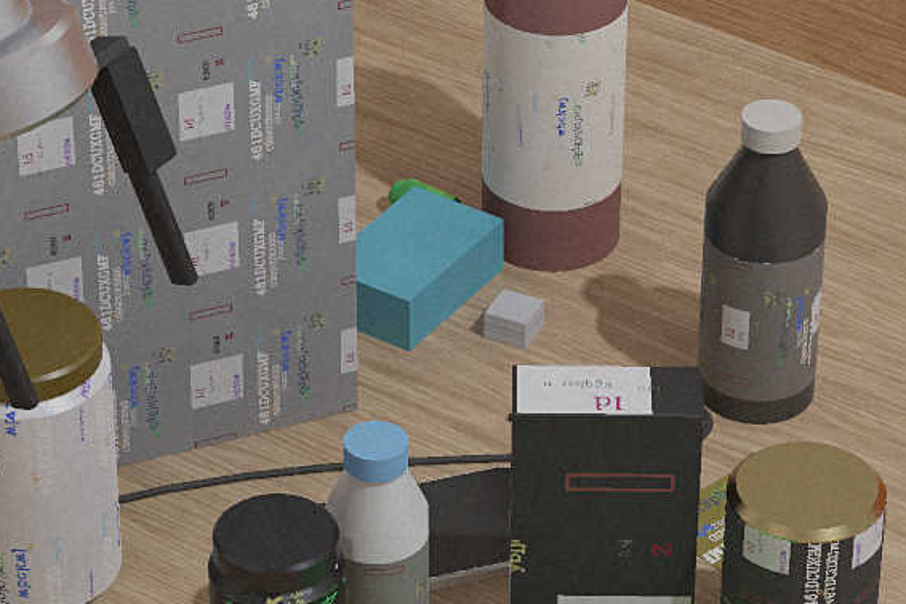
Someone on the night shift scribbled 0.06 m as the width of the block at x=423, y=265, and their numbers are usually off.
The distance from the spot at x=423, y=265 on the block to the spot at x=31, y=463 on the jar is 0.32 m.
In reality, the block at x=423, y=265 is 0.07 m wide.
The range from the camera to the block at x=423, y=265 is 2.19 m.
